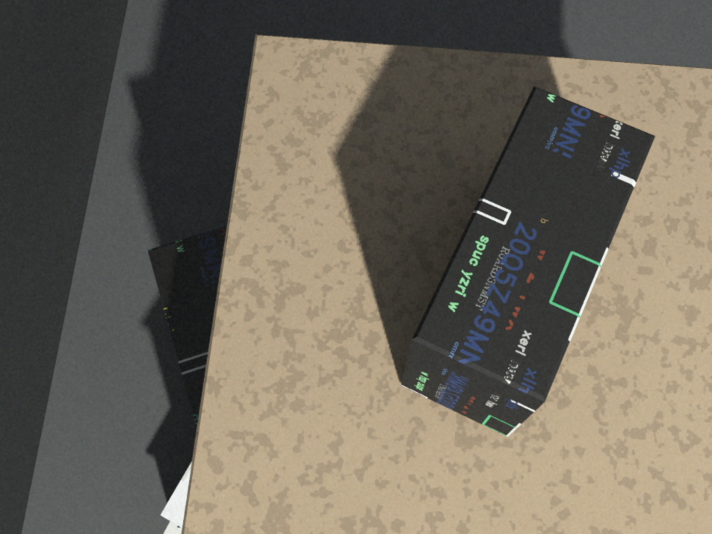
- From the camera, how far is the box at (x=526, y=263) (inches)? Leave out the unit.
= 7.2
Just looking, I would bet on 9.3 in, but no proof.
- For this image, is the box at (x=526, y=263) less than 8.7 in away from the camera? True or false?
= True.
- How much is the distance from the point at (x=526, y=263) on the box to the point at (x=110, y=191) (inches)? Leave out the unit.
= 9.8
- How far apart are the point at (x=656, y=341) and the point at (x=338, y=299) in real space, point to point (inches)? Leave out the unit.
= 3.3
